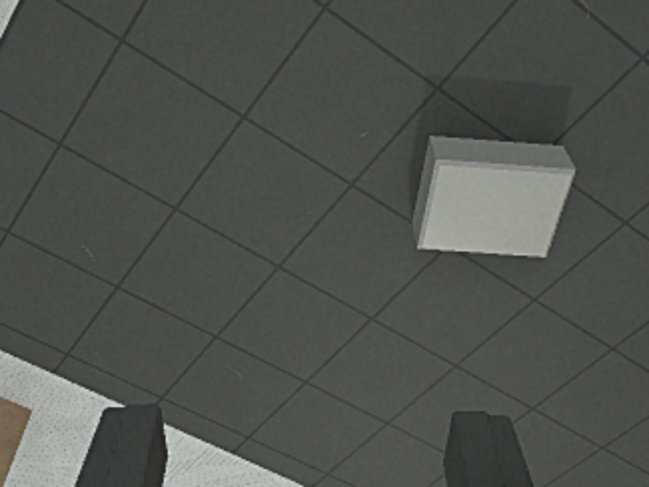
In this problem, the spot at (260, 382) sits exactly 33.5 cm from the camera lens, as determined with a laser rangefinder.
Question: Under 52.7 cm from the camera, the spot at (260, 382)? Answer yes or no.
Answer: Yes.

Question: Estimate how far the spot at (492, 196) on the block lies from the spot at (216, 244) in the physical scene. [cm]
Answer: 10.5

